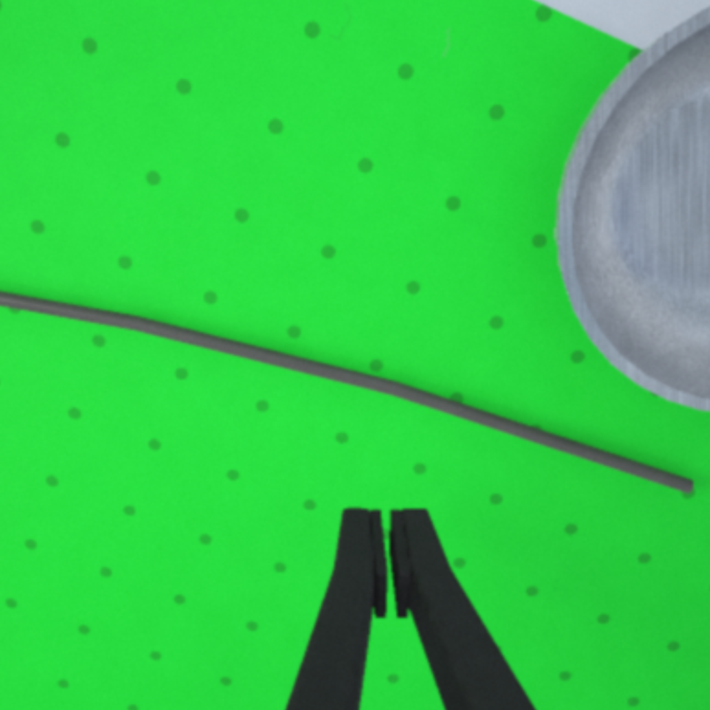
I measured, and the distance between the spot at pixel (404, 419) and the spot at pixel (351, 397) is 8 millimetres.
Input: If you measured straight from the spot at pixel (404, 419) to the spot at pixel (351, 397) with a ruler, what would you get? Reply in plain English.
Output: 8 millimetres
